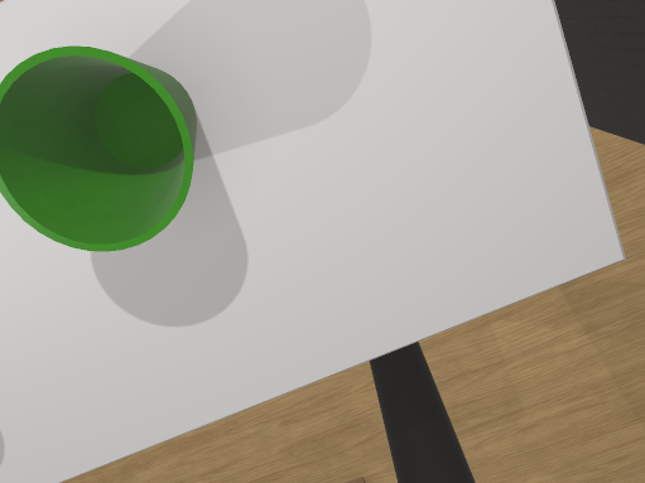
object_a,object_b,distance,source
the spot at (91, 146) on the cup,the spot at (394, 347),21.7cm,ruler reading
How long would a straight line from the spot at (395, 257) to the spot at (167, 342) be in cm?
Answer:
15.3cm.
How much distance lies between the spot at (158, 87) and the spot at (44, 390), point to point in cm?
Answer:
24.8cm.
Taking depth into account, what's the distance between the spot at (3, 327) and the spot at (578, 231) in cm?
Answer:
35.7cm.
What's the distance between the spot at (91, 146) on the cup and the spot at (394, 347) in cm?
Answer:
21.7cm.
